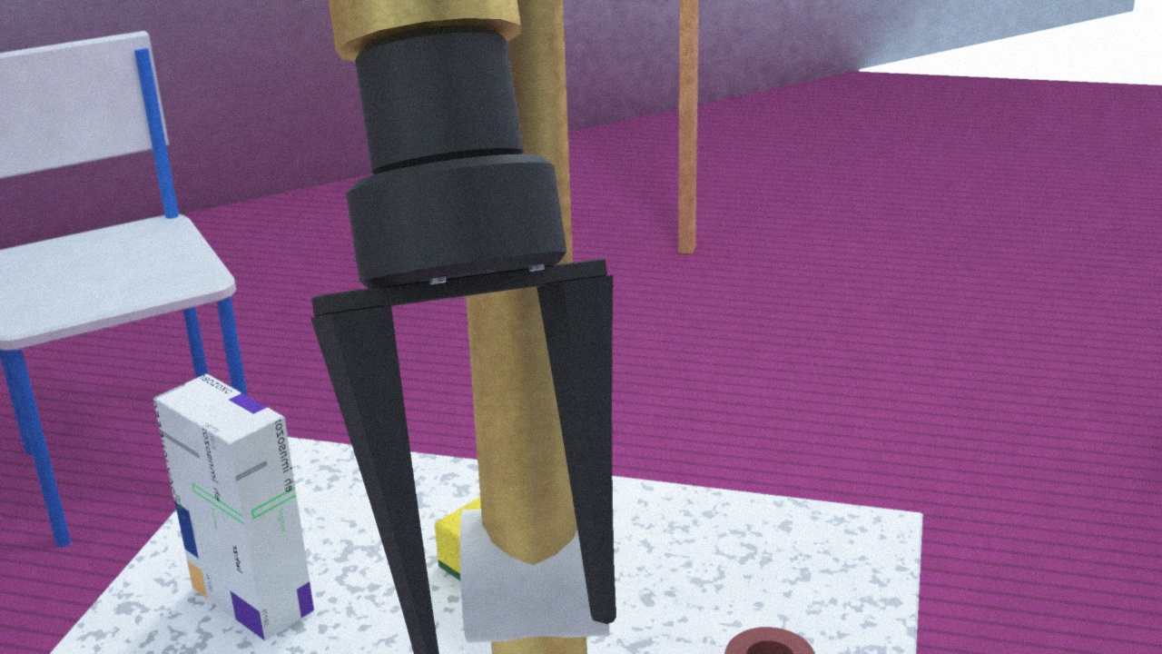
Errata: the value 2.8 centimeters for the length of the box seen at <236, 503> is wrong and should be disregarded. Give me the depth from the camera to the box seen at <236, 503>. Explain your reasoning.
Actual span ≈ 18.6 cm
Edge pixels: (212, 376), (266, 639)
Span in pixels = √((266 − 212)² + (639 − 376)²) = 268 px
Focal length ≈ 1330 px
Distance = focal length × actual span / span in pixels = 1330 × 18.6 / 268 = 92.3 cm
